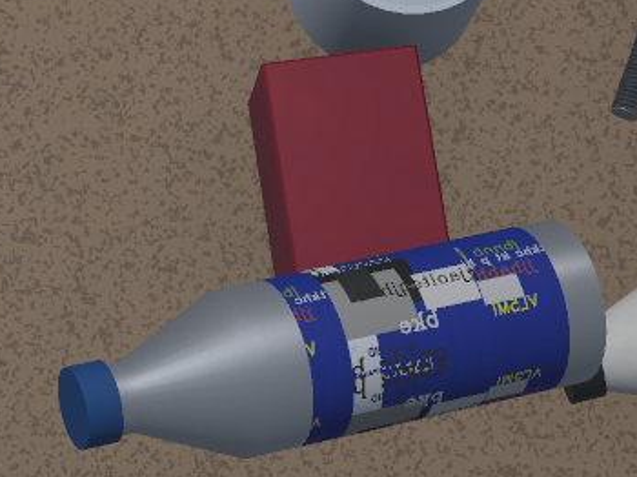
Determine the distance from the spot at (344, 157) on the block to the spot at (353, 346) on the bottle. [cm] Around 10cm
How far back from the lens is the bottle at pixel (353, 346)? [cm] Around 119cm
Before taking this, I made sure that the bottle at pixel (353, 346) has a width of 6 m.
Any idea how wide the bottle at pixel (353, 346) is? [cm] It looks closer to 6cm, so I'd double-check that 6 m.
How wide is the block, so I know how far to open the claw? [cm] Around 7cm
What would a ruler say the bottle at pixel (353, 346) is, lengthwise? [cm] Around 20cm
